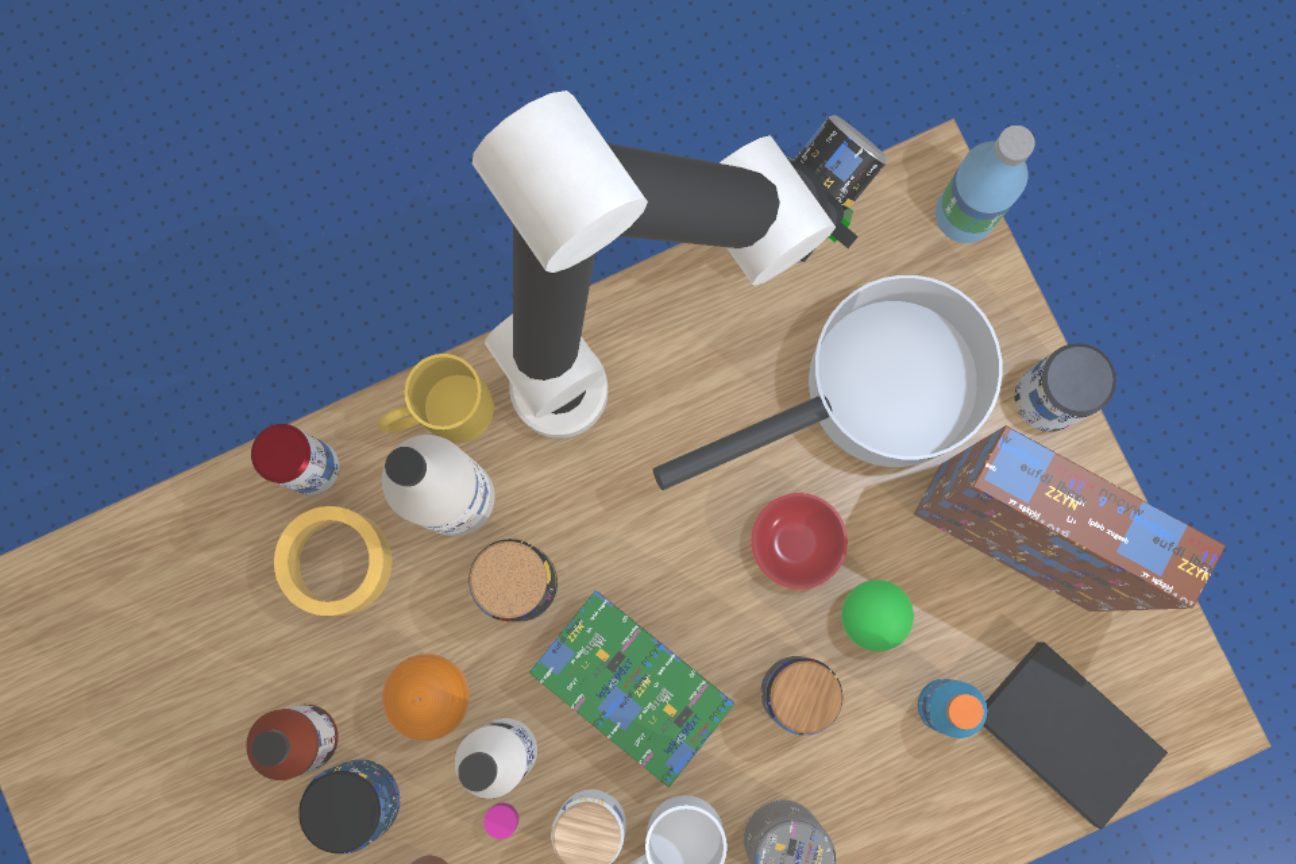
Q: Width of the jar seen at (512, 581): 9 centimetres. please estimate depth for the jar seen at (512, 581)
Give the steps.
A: Actual size = 9.0 cm, as given
Opposite edges: (469, 580), (556, 580)
Size in pixels = 556 - 469 = 87 px
Focal length ≈ 1610 px
Depth = focal length * actual size / size in pixels = 1610 * 9.0 / 87 = 166.6 cm
